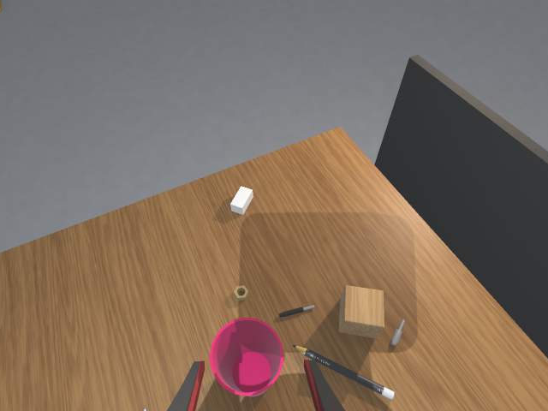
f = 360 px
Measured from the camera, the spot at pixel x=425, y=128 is 76 centimeters away.
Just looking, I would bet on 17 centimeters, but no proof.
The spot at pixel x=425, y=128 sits 76 centimeters from the camera.
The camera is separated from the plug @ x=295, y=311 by 53.1 centimeters.
